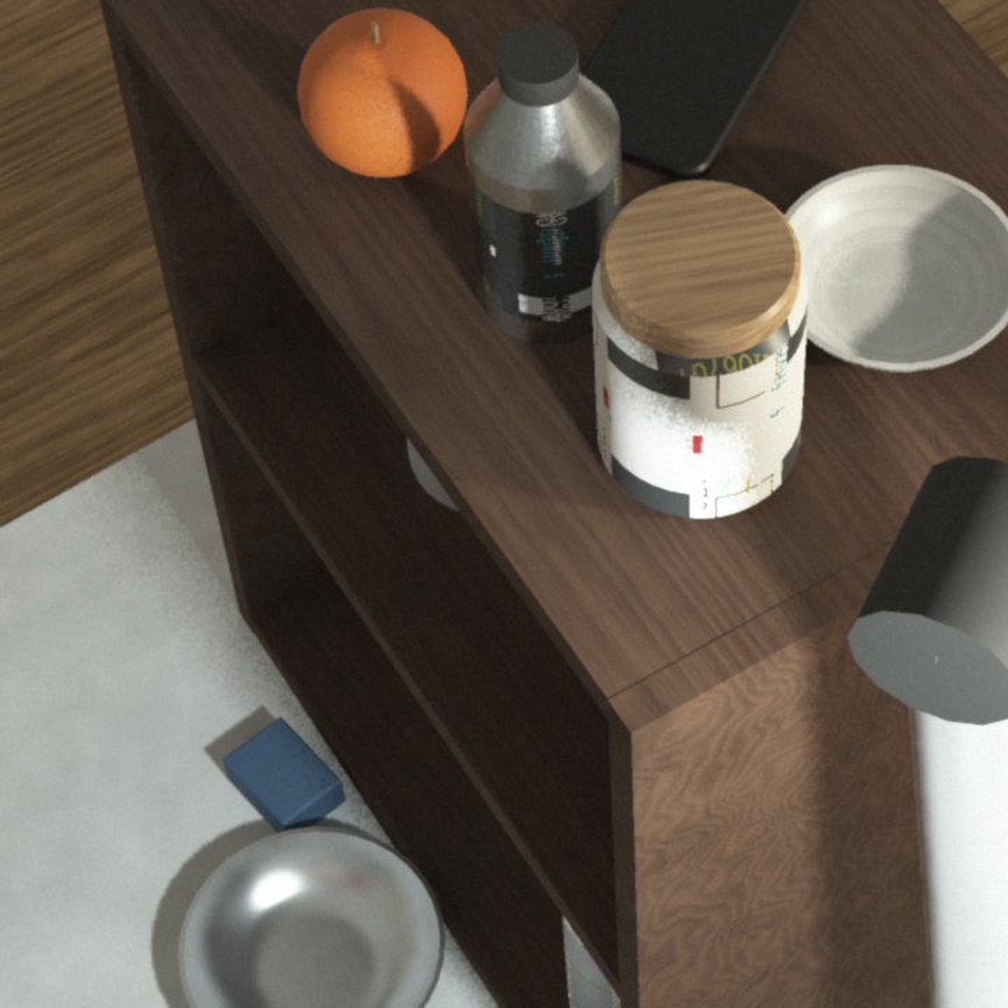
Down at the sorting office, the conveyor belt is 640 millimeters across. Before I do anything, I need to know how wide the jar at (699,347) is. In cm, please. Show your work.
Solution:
Distance ≈ 116.4 cm
Edges: (594, 349), (804, 349)
Size in pixels = 804 - 594 = 210 px
Focal length ≈ 3170 px
Real size = distance * size in pixels / focal length = 116.4 * 210 / 3170 = 7.7 cm
